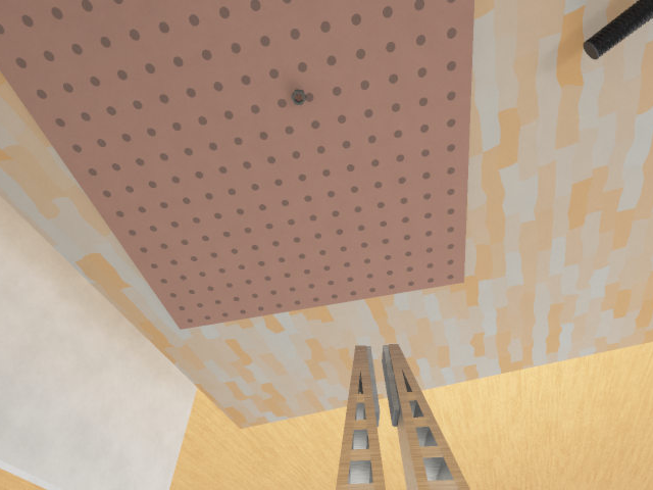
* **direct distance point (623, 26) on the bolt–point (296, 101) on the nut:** 29 cm.
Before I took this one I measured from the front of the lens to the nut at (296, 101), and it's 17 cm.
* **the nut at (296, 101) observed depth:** 17 cm.
